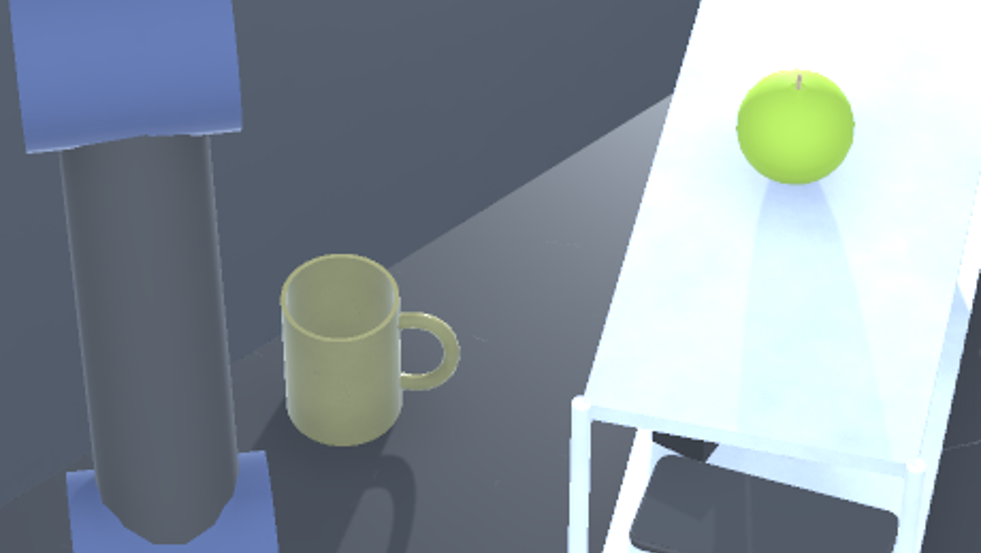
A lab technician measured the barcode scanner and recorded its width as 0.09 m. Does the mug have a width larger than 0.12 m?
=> No.
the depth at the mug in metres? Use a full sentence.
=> Seen from the camera, the mug lies at a depth of 2.33 m.
